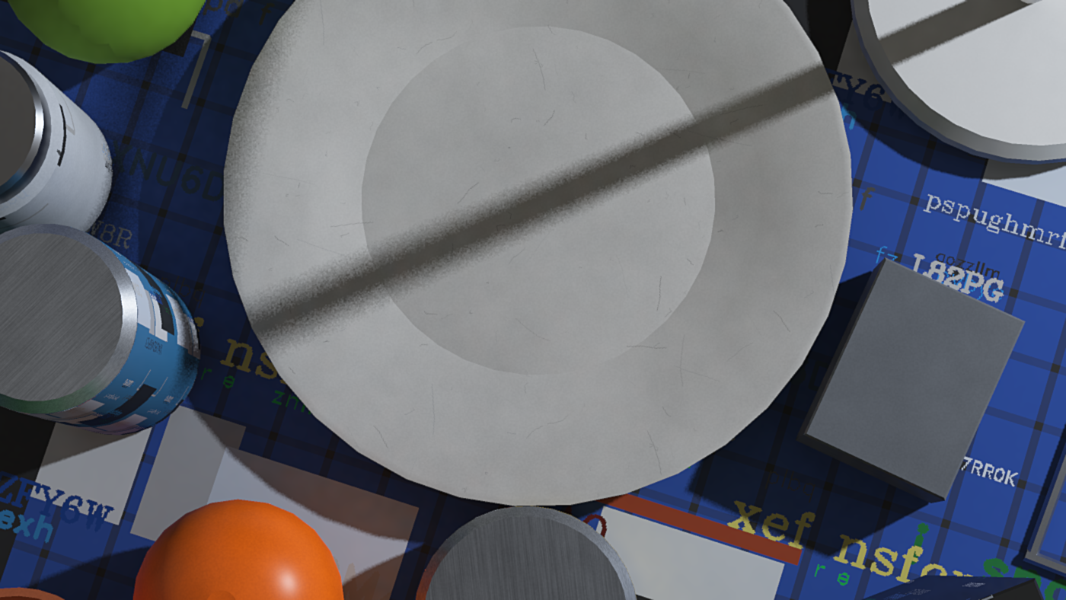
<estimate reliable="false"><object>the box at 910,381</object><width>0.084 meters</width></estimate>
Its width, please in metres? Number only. 0.06
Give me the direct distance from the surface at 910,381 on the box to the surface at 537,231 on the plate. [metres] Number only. 0.158
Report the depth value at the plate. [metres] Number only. 0.815
